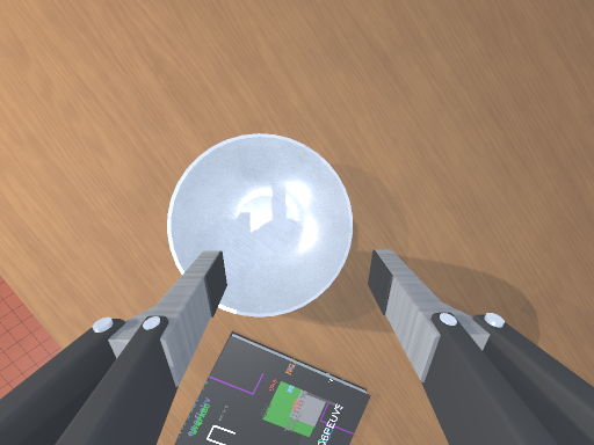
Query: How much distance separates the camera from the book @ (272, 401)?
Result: about 22.8 cm
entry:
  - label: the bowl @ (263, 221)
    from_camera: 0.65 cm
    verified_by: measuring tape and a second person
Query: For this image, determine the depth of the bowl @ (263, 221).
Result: I think there's been a mix-up: it looks like 23.8 cm, not 0.65 cm.
